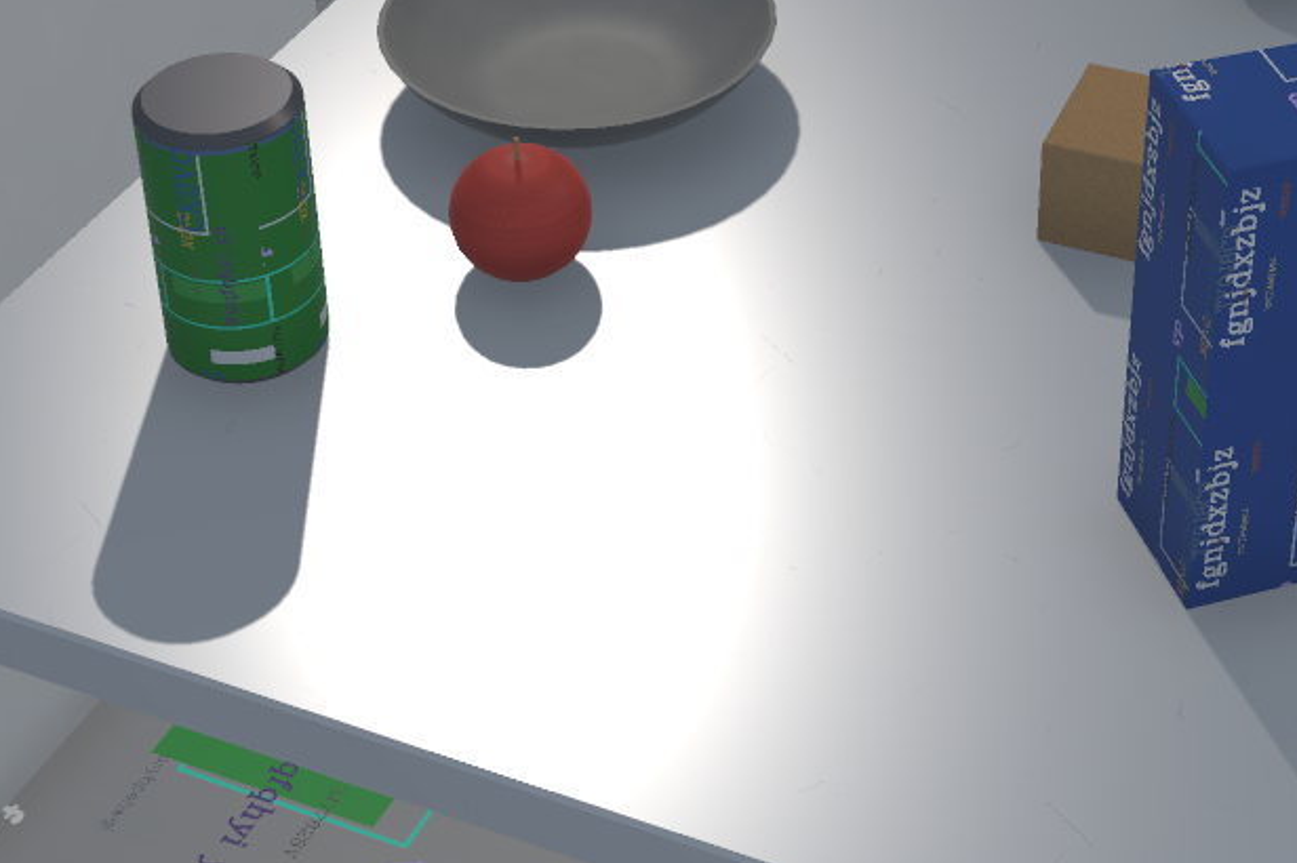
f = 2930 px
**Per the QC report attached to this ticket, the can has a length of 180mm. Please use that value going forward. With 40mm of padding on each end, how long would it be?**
260mm

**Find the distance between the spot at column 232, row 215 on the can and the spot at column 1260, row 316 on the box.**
550mm

